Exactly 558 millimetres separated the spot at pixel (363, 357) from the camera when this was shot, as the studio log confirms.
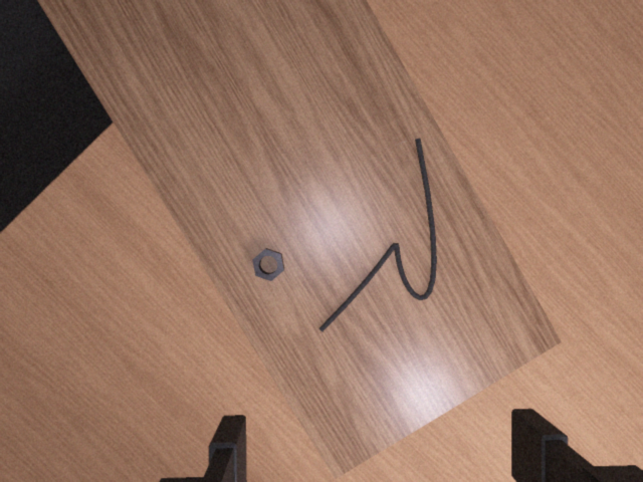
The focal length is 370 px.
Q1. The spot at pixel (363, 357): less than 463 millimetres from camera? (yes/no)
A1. no

